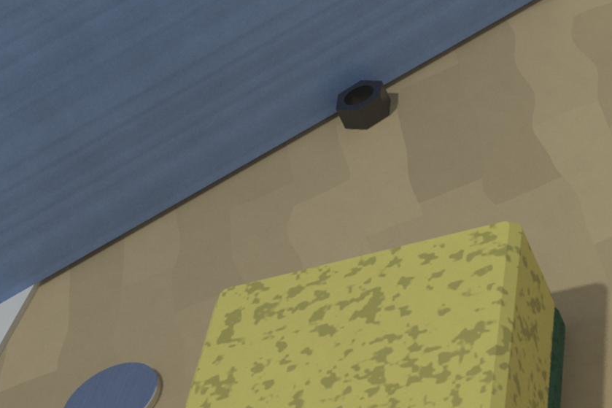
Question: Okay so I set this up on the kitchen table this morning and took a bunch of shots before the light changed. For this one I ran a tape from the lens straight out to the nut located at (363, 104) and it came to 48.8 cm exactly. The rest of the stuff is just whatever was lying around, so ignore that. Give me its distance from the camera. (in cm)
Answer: 48.8 cm

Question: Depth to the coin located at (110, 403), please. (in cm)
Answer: ~43.6 cm

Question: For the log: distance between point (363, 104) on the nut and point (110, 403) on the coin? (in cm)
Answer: ~10.9 cm

